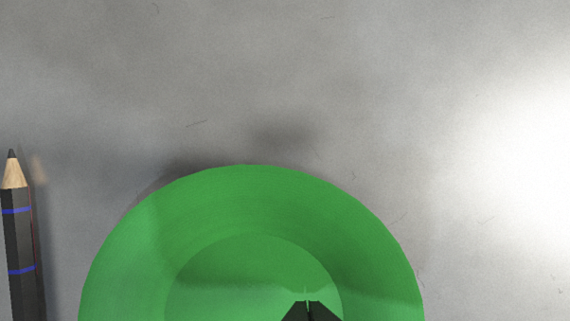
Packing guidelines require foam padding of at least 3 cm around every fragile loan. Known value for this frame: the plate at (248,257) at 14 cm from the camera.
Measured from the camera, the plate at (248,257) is 14 cm away.
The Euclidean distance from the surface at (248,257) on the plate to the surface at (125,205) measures 6 cm.
